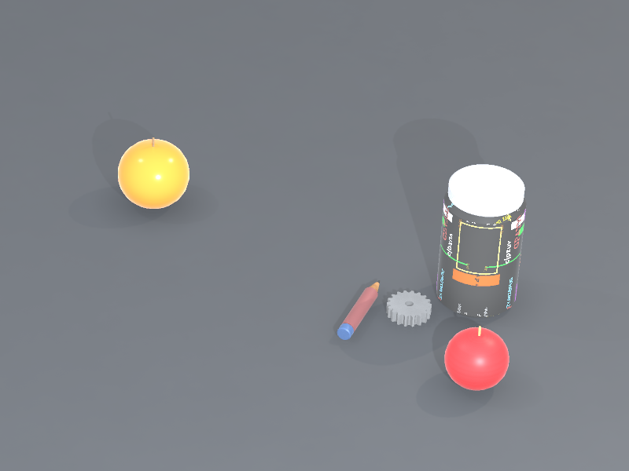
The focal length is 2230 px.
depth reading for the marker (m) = 2.22
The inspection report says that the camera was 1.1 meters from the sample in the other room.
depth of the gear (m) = 2.23
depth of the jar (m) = 2.18
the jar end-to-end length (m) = 0.15
